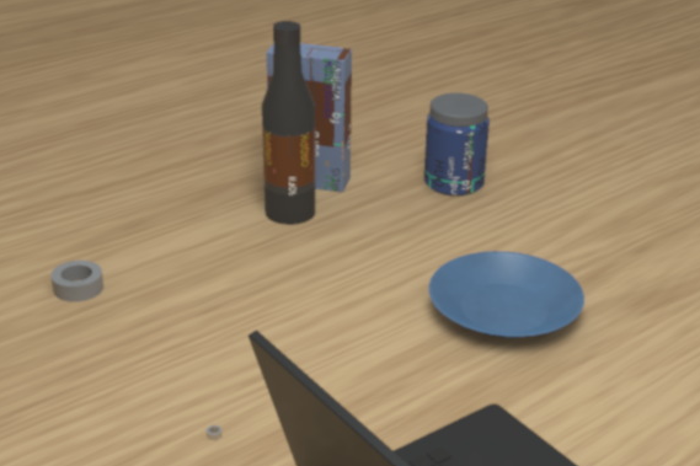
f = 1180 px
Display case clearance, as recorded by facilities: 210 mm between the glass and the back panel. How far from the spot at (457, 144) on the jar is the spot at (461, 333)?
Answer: Approximately 298 mm.
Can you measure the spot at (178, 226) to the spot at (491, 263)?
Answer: Just about 366 mm.
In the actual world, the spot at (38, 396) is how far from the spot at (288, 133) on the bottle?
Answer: 407 mm or so.
